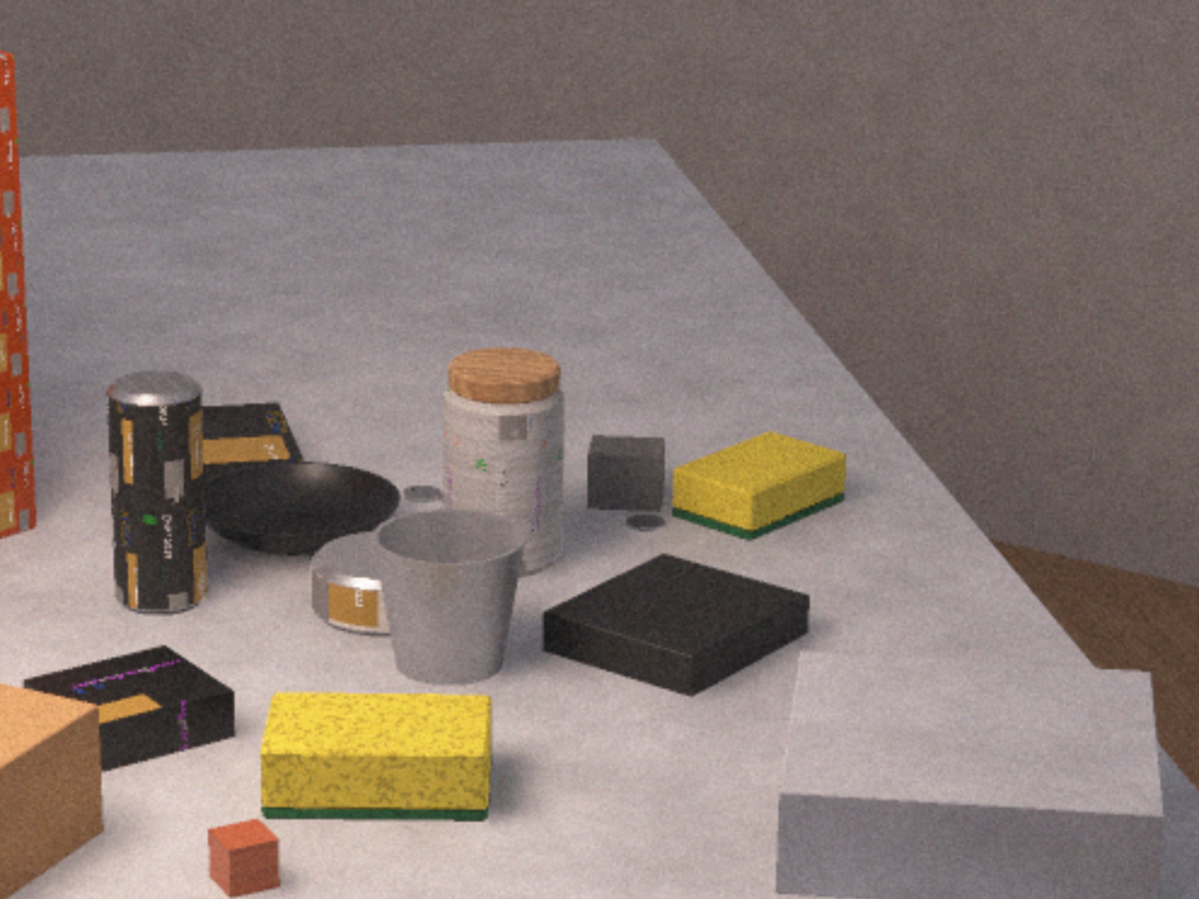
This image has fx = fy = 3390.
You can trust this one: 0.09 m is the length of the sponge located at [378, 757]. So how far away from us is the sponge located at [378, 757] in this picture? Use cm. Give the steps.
Actual span ~ 9.0 cm (given)
Endpoints: (262, 755), (489, 758)
Apparent span = sqrt((489 - 262)**2 + (758 - 755)**2) = 227 px
Distance = focal length * actual span / apparent span = 3390 * 9.0 / 227 = 134.4 cm
